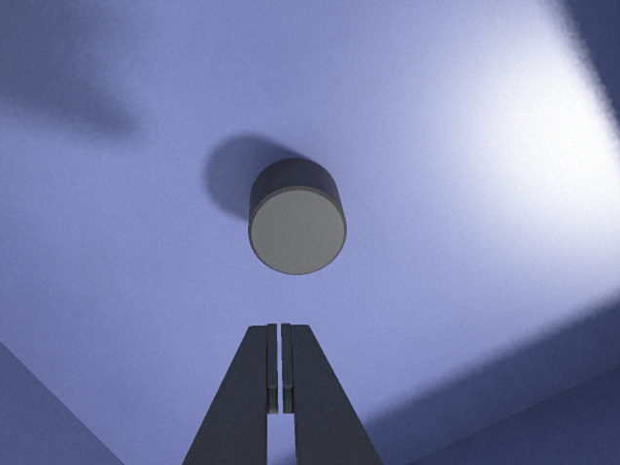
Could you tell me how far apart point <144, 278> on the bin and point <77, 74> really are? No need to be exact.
8 cm or so.
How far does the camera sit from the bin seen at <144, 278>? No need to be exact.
The depth is 24 cm.
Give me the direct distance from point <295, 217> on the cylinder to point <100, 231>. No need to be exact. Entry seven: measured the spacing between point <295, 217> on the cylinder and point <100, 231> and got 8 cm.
8 cm, as you mentioned.
